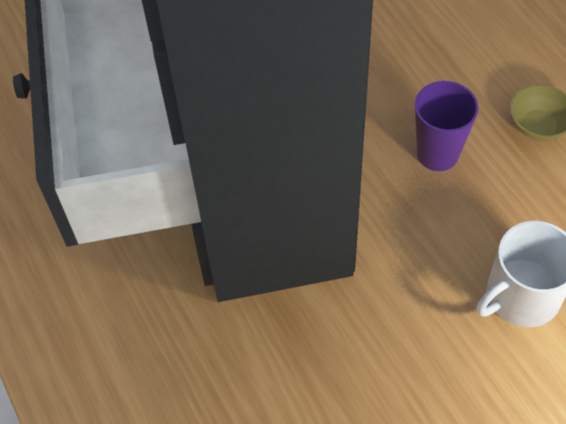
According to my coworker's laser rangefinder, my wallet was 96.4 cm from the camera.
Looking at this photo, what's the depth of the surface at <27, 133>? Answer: 129.3 cm
